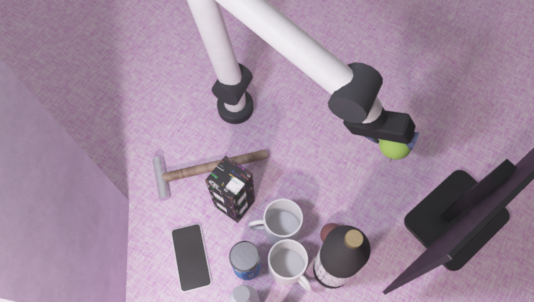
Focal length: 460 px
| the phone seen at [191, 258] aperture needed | 7 cm |
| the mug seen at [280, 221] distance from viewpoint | 112 cm |
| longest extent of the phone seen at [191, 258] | 15 cm |
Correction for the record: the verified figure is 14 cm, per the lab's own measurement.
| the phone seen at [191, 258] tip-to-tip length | 14 cm |
